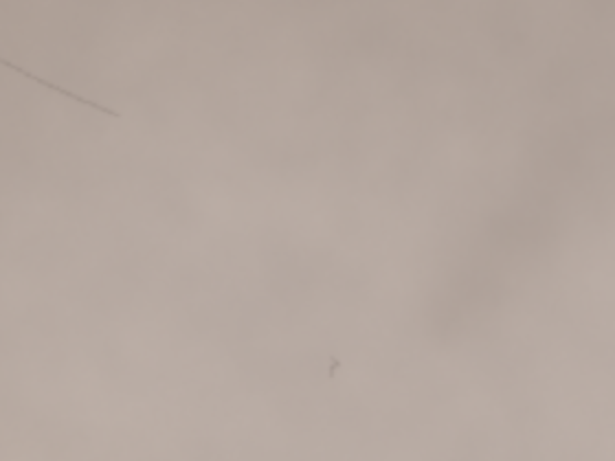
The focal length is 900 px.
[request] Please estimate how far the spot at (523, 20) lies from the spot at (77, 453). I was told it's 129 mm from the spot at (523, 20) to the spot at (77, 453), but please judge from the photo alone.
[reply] approximately 95 mm
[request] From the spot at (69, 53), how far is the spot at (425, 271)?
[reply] approximately 62 mm
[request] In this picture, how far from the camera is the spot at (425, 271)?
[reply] approximately 139 mm
